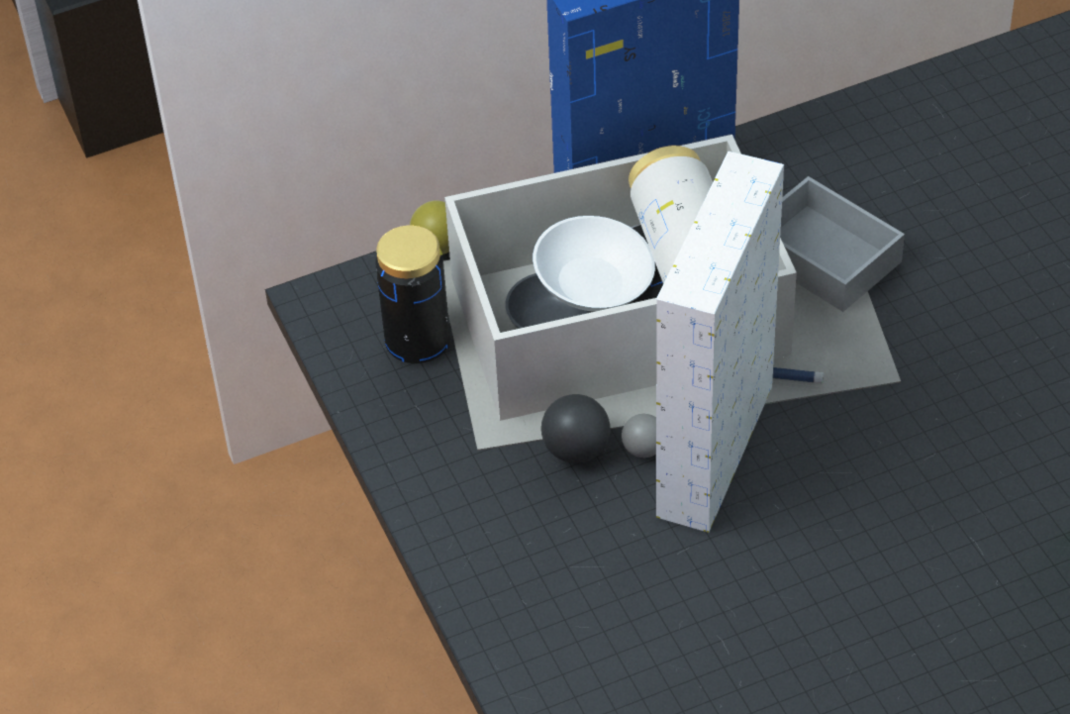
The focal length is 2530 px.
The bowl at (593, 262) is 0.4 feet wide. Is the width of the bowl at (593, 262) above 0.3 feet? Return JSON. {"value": true}
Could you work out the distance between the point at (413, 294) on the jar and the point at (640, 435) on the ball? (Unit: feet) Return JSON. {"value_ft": 0.9}
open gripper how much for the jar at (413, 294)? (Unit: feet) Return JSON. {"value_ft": 0.2}
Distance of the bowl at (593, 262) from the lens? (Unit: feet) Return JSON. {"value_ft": 8.5}
